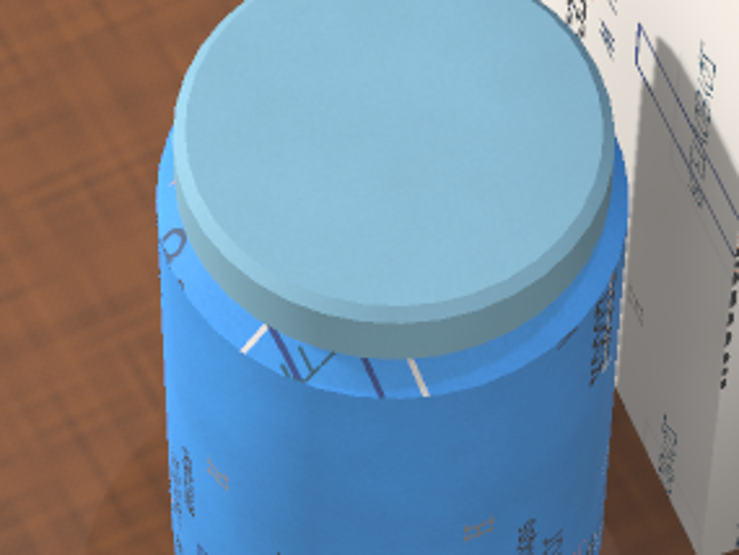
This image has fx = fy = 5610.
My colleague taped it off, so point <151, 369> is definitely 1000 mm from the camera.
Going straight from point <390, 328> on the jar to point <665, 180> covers 81 mm.
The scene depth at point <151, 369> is 1000 mm.
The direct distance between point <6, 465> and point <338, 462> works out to 117 mm.
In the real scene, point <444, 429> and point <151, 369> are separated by 131 mm, point to point.
